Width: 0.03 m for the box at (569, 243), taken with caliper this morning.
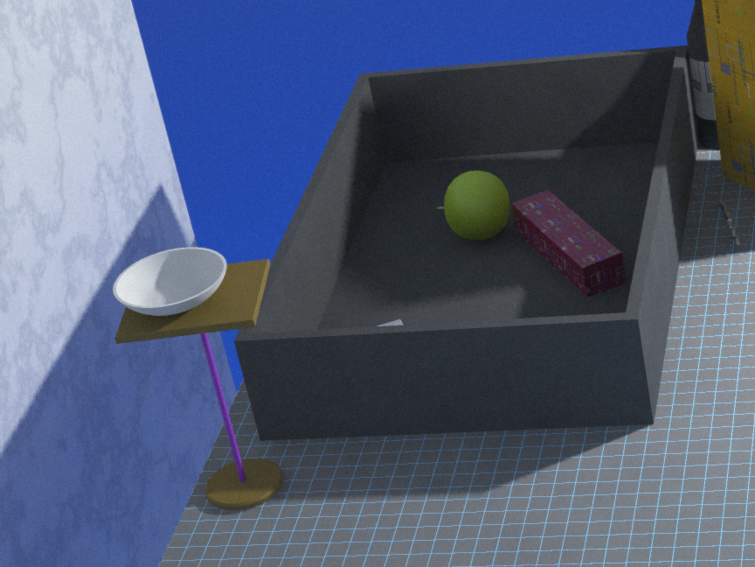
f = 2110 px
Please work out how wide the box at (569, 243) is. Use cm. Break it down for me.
Physical size ≈ 3.0 cm (your figure)
So the width is 3.0 cm.
